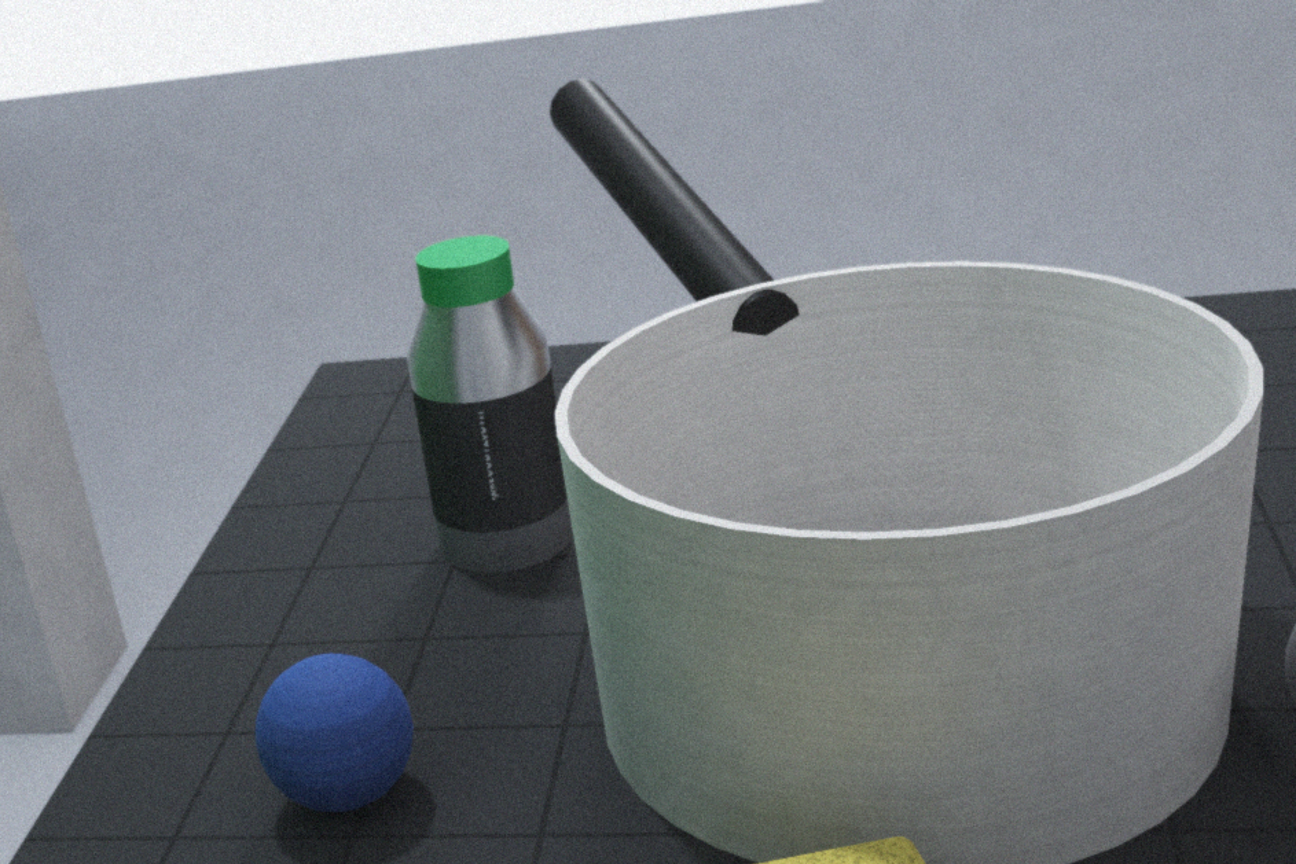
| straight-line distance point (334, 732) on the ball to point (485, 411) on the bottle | 14.7 cm |
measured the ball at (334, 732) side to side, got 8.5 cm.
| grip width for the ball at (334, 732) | 8.5 cm |
